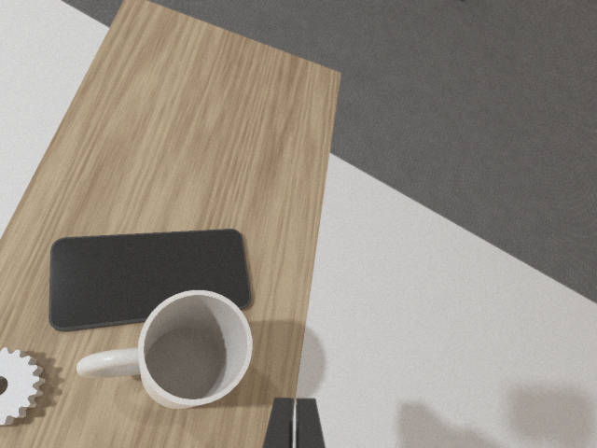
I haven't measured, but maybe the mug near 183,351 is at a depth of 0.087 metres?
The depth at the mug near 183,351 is 0.345 metres.
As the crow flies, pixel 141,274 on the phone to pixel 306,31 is 1.745 metres.
